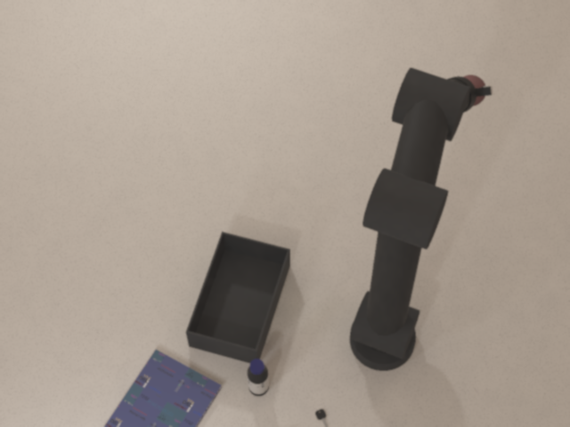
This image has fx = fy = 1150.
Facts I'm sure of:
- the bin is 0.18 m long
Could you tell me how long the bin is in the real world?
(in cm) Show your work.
True span ≈ 18.0 cm (given)
So the length is 18.0 cm.
